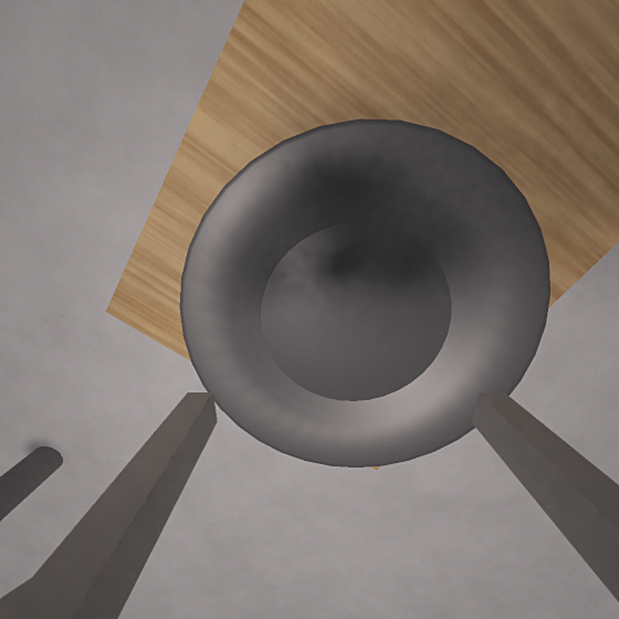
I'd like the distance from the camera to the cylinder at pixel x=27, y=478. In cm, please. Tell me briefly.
Approximately 22.9 cm.
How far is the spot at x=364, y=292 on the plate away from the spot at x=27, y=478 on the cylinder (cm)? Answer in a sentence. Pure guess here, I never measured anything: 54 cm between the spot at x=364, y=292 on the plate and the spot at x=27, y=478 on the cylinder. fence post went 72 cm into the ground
That's roughly 34.4 cm.
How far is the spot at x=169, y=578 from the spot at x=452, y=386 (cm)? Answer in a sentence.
My estimate is 41.6 cm.
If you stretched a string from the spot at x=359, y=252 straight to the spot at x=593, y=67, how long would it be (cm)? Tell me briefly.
Estimated: 16.6 cm.
